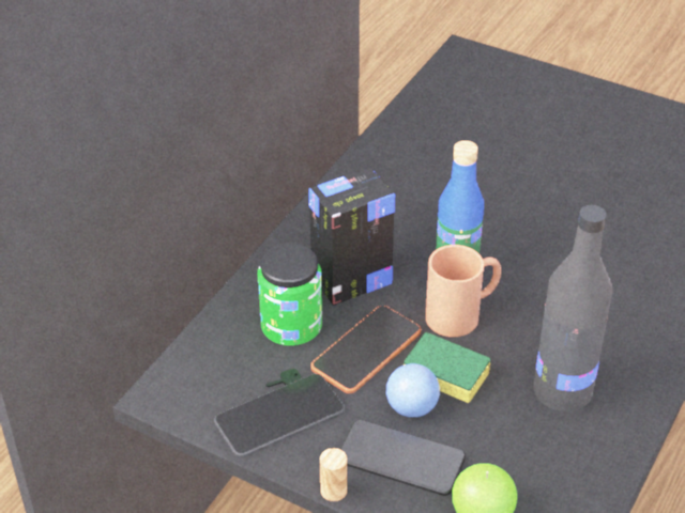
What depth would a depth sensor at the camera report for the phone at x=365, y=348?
1.71m
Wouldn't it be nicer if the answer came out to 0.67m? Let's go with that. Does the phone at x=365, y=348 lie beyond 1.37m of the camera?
yes
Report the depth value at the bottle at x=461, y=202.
1.7m
